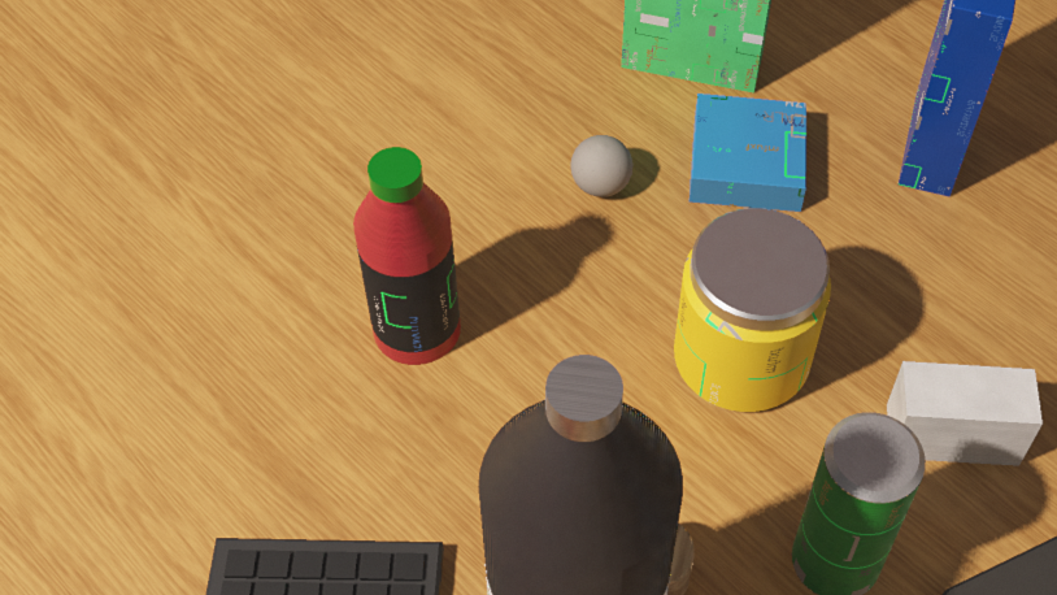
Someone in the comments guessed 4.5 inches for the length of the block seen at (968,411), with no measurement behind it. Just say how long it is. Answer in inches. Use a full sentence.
Along its longest axis, the block seen at (968,411) measures 3.6 inches.
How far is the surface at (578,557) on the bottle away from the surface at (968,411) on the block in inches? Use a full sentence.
The 3D distance between the surface at (578,557) on the bottle and the surface at (968,411) on the block comes to 13.8 inches.
